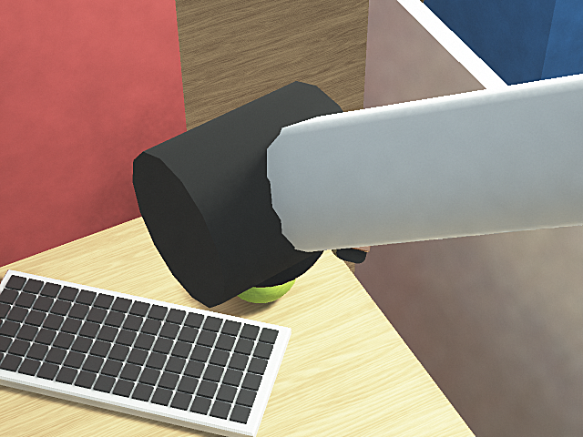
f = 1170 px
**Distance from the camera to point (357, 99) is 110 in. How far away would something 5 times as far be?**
550 in

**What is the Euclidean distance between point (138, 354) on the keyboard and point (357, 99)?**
around 66.6 in

